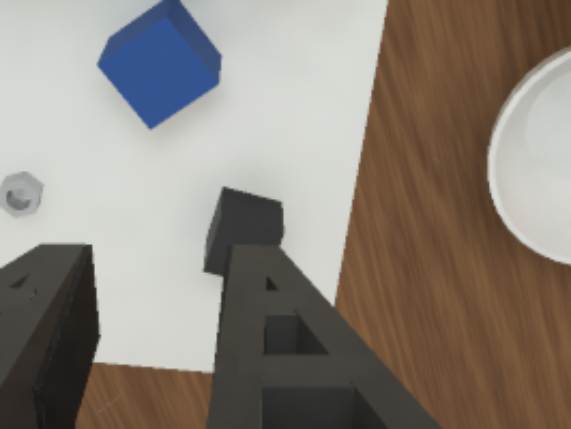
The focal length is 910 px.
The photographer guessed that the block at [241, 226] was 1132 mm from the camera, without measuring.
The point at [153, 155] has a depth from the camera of 453 mm.
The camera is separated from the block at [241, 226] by 438 mm.
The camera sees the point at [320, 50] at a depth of 429 mm.
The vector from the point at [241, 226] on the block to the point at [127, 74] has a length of 94 mm.
